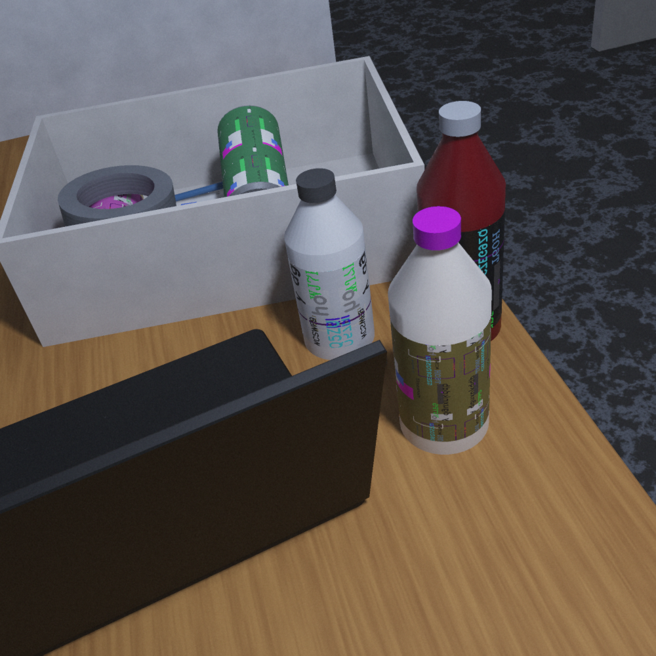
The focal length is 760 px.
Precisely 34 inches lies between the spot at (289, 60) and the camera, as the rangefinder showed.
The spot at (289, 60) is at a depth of 34 inches.
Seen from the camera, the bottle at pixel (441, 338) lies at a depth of 15 inches.
